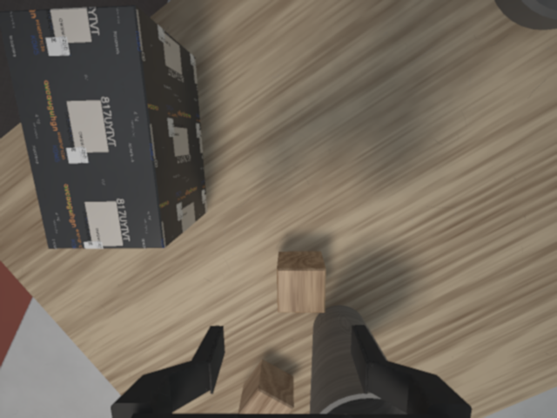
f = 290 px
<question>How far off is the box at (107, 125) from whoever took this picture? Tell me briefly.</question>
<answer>6 inches, roughly.</answer>
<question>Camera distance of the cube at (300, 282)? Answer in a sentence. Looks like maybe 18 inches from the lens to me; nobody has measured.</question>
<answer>It's about 8 inches away.</answer>
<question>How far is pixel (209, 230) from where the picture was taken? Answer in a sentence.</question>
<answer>That's 10 inches.</answer>
